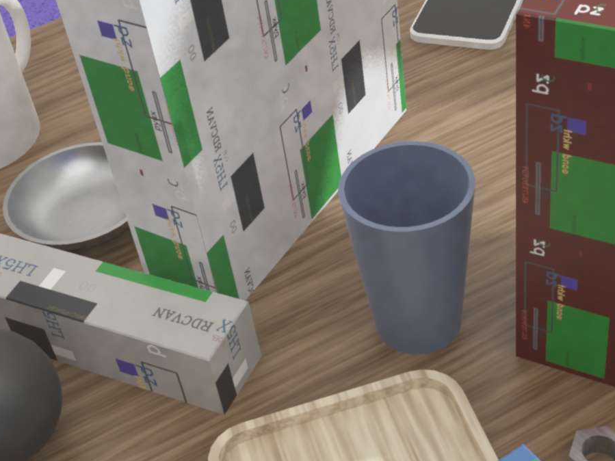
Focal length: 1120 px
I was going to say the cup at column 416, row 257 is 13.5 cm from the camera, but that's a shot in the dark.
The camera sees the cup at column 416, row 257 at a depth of 53.5 cm.
